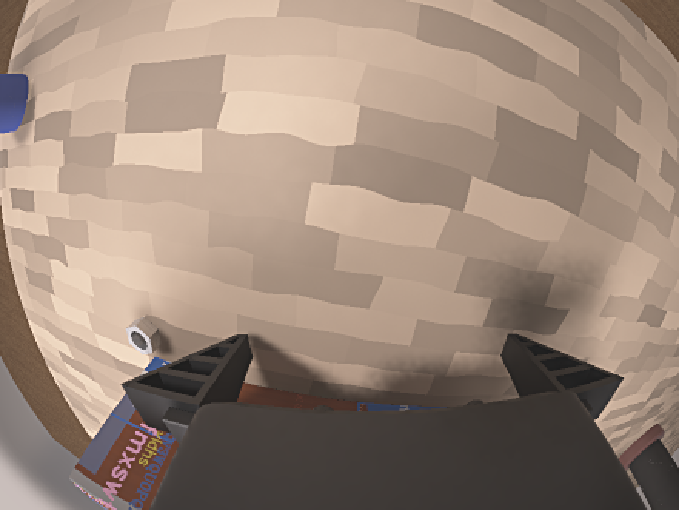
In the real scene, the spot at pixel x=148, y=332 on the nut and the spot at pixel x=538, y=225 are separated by 6.9 inches, point to point.
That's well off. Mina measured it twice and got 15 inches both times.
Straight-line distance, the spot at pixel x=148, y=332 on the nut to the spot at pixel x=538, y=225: 15 inches.
